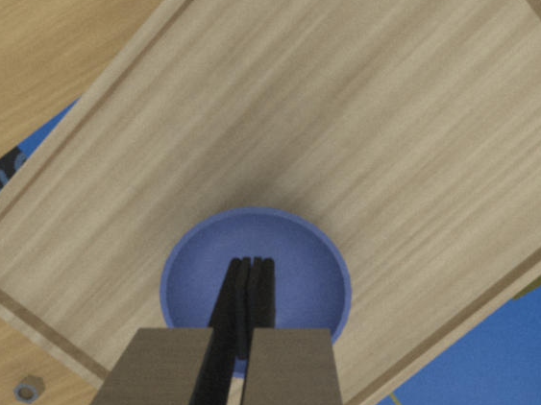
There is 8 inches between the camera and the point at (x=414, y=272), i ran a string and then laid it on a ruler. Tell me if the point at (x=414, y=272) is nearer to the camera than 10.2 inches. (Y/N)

Y

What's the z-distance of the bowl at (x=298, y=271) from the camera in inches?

7.9 inches

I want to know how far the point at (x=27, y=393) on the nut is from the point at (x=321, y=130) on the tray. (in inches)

9.3 inches

